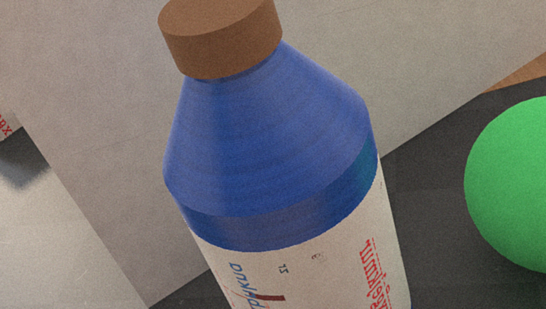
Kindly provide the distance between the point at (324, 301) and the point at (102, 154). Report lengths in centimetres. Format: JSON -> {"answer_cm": 10.5}
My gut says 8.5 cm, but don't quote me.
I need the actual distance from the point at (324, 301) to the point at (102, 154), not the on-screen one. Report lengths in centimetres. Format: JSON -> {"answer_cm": 10.5}
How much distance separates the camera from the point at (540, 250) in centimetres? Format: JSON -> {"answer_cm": 21.7}
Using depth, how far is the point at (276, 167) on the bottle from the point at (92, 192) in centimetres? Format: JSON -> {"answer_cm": 11}
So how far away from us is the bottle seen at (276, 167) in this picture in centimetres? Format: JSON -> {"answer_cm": 16.4}
